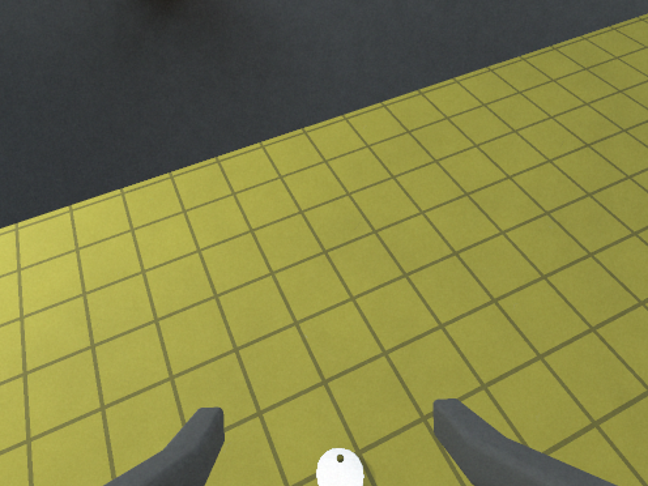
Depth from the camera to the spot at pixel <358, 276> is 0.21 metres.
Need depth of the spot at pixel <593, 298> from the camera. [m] It's 0.2 metres away.
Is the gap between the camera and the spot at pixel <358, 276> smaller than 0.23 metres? Yes
